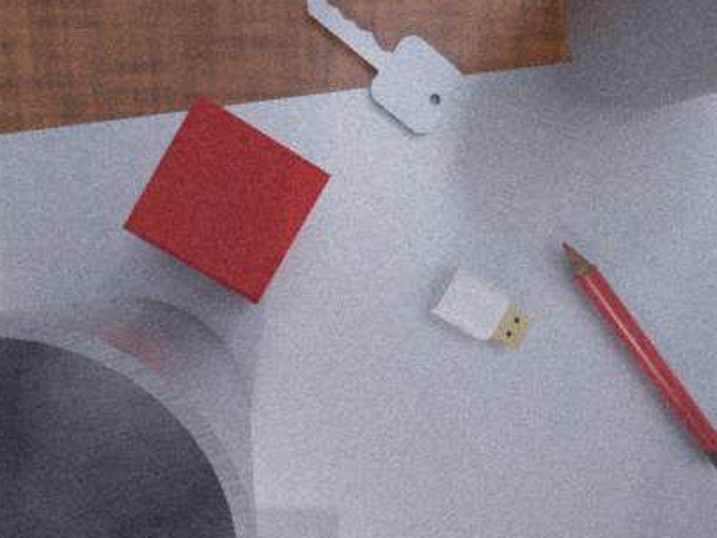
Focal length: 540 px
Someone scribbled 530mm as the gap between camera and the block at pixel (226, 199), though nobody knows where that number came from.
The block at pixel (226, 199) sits 141mm from the camera.
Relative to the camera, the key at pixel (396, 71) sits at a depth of 190mm.
